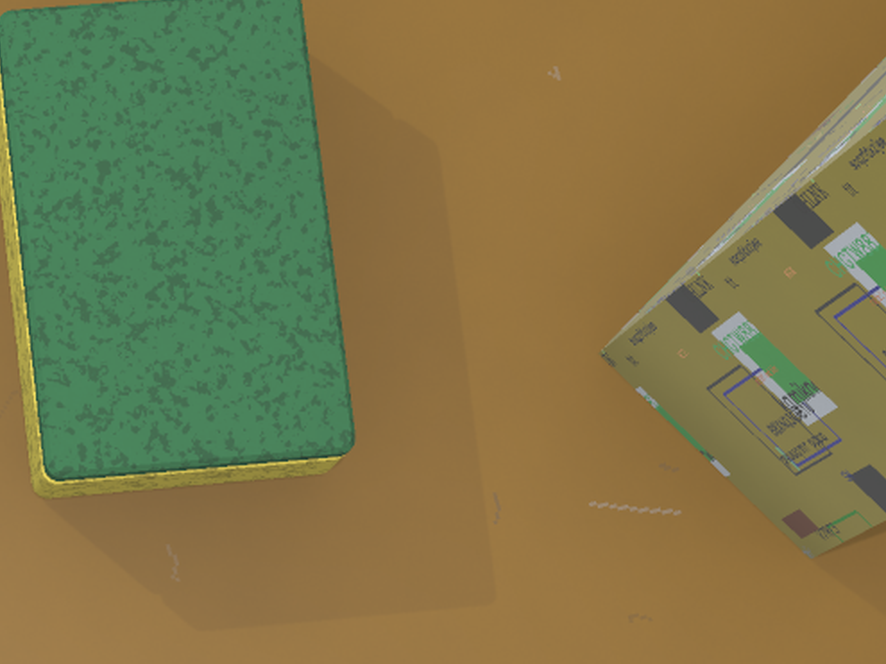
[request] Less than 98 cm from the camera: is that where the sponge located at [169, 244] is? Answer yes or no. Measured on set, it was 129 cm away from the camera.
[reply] No
